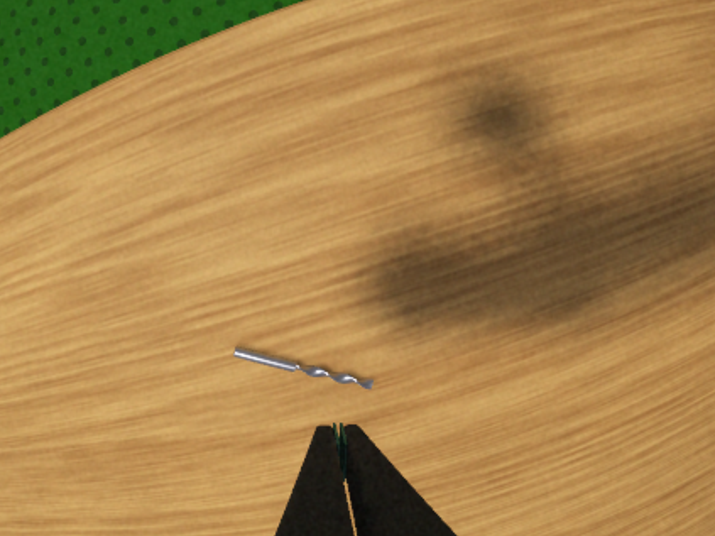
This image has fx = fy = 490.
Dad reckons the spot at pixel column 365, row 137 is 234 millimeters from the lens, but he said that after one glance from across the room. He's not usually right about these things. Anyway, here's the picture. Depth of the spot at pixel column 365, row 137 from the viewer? 235 millimeters
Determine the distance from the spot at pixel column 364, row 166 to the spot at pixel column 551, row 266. 116 millimeters
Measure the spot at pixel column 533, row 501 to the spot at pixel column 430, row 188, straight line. 225 millimeters
